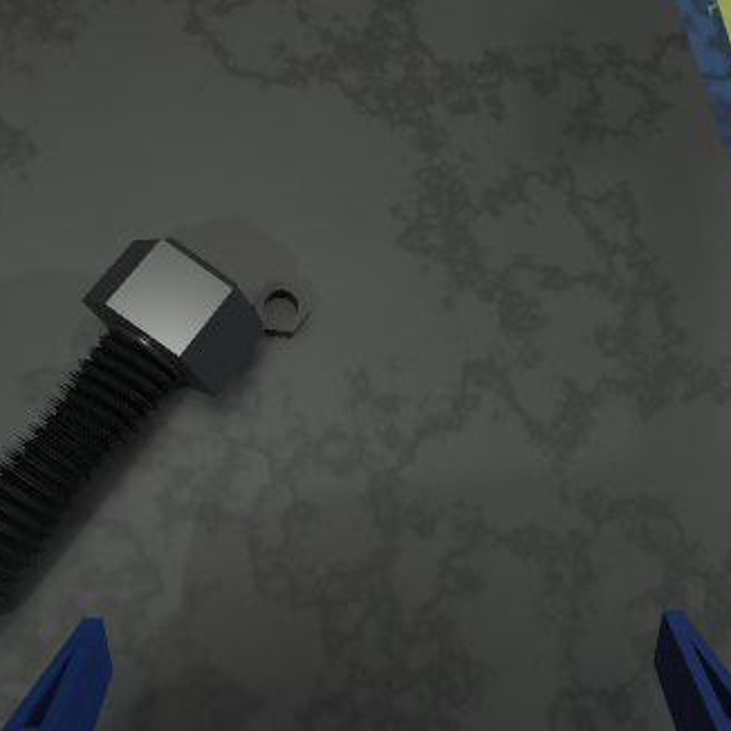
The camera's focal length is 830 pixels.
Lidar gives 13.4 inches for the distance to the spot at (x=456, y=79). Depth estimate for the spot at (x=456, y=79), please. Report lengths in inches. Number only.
13.4
